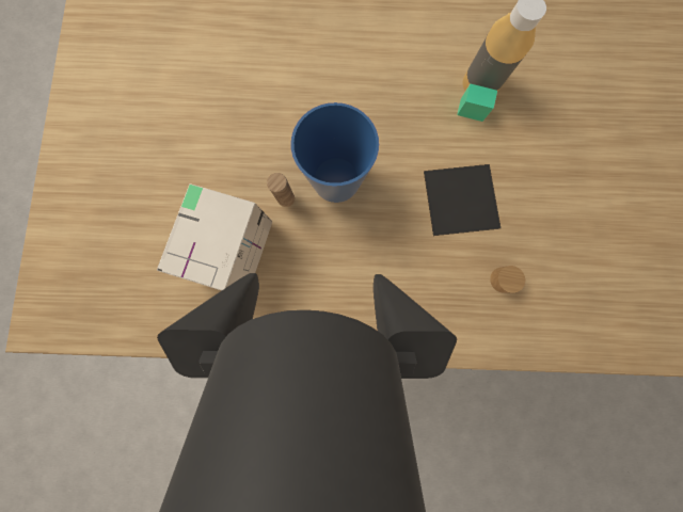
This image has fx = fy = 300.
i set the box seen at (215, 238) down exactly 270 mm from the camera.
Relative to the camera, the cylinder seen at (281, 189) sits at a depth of 296 mm.
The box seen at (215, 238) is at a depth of 270 mm.
